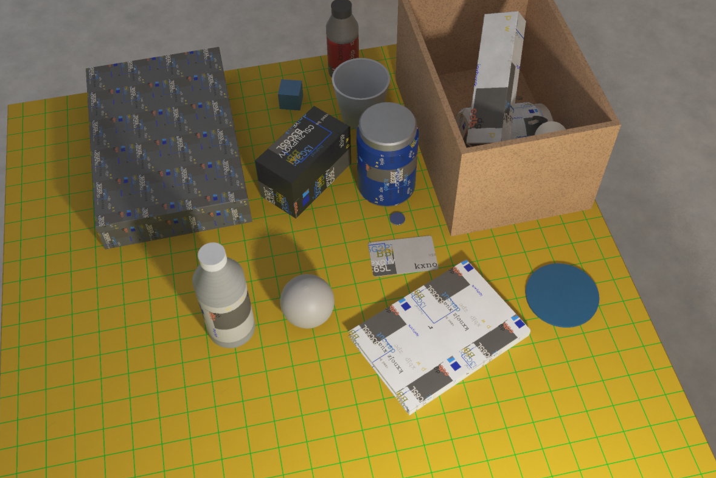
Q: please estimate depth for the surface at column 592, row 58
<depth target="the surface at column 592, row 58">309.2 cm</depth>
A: 309.2 cm
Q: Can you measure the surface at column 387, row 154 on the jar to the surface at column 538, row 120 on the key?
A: About 27.5 cm
